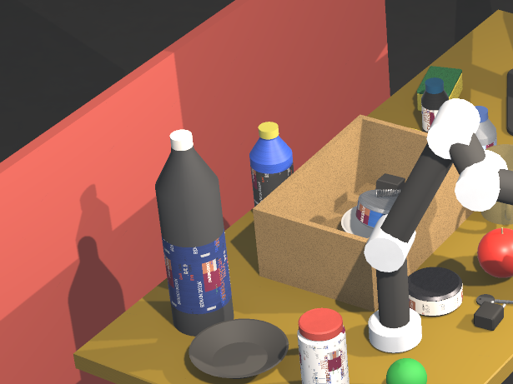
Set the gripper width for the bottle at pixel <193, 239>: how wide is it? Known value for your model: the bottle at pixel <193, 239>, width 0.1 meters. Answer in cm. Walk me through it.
True span: about 10.0 cm (as stated)
No estimate is needed, so the answer is 10.0 cm.
